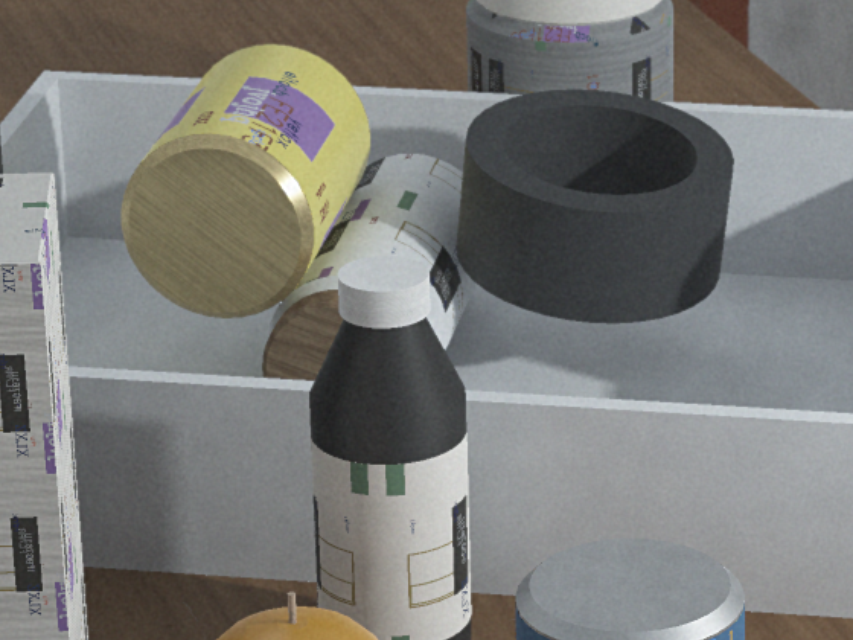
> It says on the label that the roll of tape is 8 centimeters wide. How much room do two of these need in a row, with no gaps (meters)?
0.16 metres
